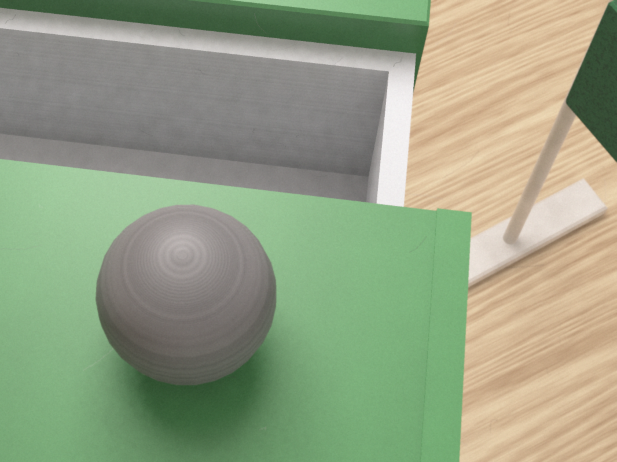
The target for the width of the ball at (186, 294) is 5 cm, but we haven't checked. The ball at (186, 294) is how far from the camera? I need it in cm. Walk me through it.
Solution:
True size ≈ 4.2 cm
Edges: (95, 294), (276, 294)
Size in the image = 276 − 95 = 181 px
Focal length ≈ 1130 px
Distance = focal length × true size ÷ size in the image = 1130 × 4.2 ÷ 181 = 26.2 cm
